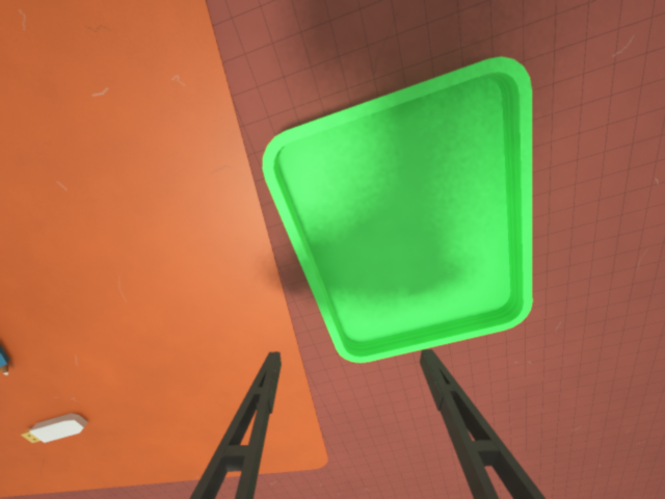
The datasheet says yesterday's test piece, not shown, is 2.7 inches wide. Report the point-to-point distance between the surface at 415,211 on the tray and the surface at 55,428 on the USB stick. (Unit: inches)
Straight line: 12.3 inches.

